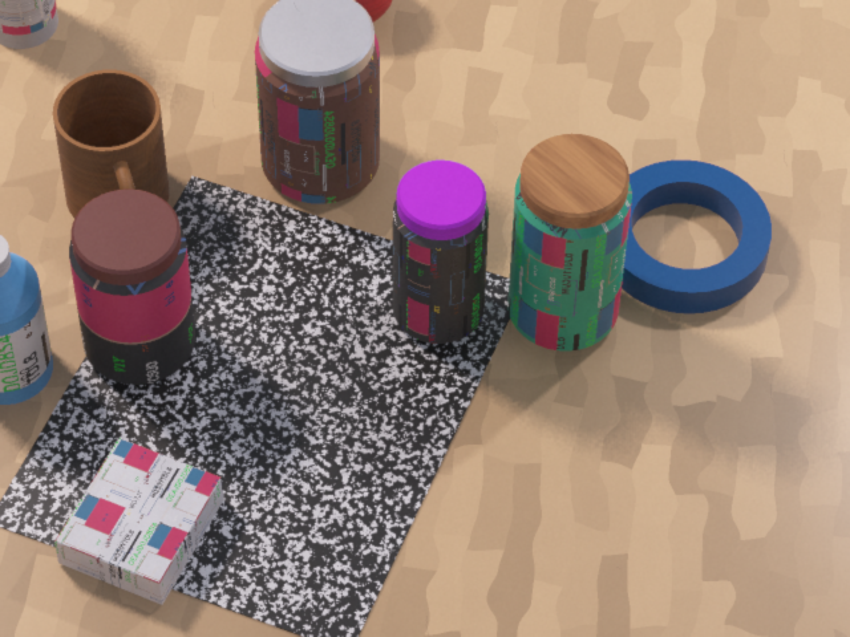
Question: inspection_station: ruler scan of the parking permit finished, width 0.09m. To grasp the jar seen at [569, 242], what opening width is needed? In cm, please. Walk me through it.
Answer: Depth ≈ 170.5 cm
Opposite edges: (513, 236), (624, 248)
Apparent size = √((624 − 513)² + (248 − 236)²) = 112 px
Focal length ≈ 2660 px
True size = depth × apparent size / focal length = 170.5 × 112 / 2660 = 7.2 cm
